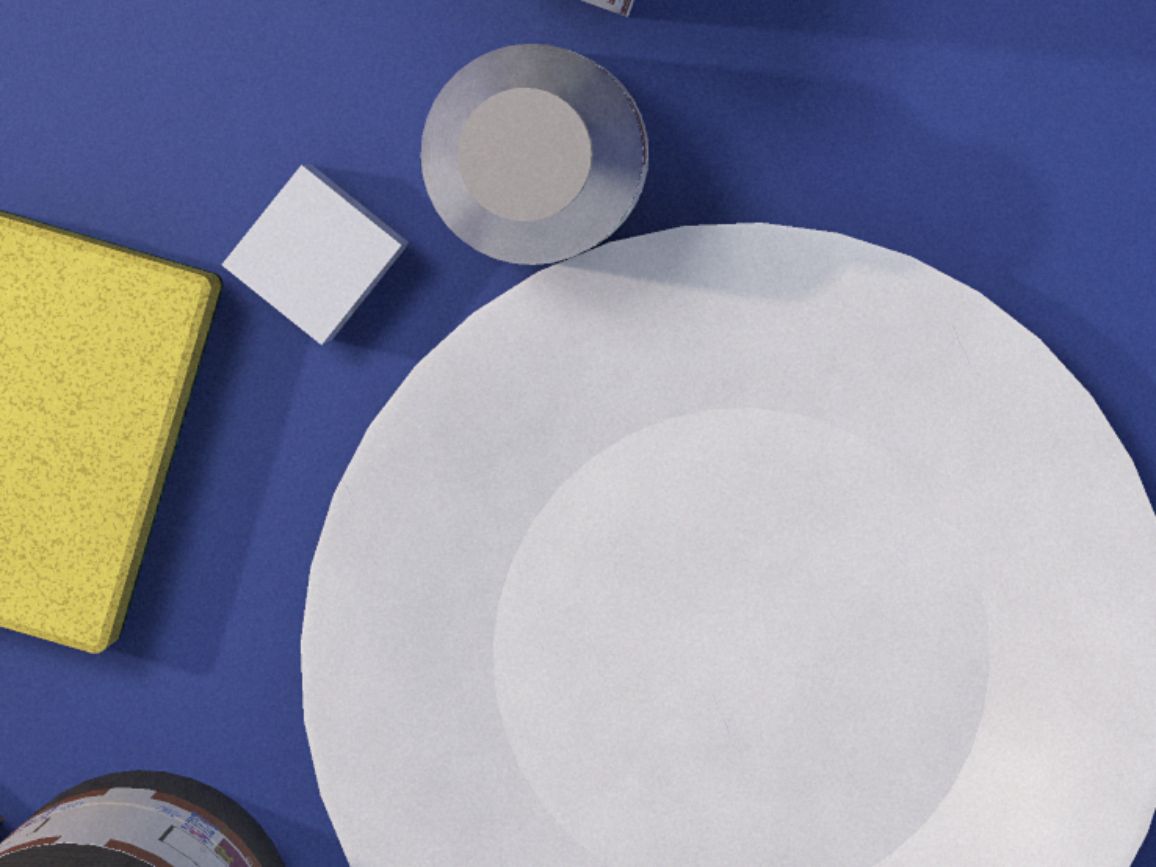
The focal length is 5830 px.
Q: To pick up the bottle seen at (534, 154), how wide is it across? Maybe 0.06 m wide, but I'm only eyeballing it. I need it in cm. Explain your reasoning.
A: Depth ≈ 134.3 cm
Endpoints: (422, 154), (649, 154)
Size in pixels = 649 - 422 = 227 px
Actual size = depth * size in pixels / focal length = 134.3 * 227 / 5830 = 5.2 cm
